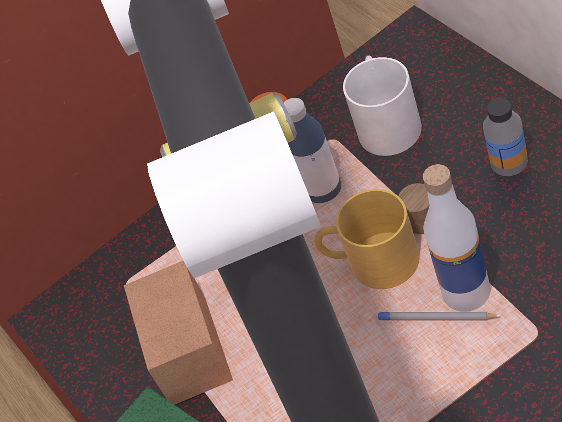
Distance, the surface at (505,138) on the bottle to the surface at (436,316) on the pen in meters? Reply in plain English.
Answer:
approx 0.25 m
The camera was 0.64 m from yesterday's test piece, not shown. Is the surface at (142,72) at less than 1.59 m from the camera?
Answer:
no
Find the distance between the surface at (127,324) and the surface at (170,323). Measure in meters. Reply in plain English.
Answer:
About 0.15 m.
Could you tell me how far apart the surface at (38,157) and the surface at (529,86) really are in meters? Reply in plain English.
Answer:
They're about 0.77 m apart.
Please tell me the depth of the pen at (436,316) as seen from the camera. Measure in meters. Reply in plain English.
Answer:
I'd estimate 1.54 m.
